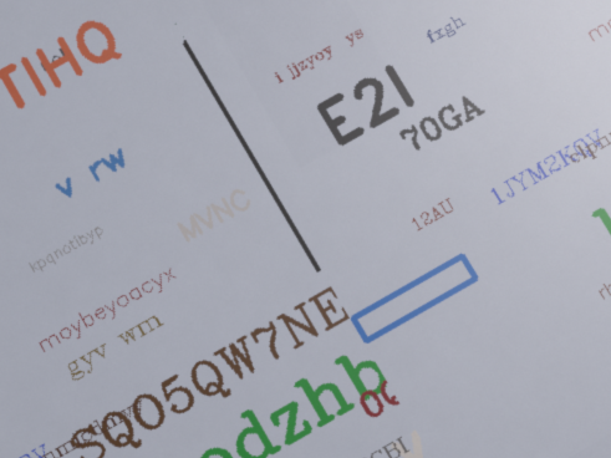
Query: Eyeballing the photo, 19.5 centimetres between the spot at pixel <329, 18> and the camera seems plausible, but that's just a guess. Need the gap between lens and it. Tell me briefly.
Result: About 23.5 centimetres from the camera.
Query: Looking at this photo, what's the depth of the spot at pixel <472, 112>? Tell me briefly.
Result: About 23.3 centimetres.
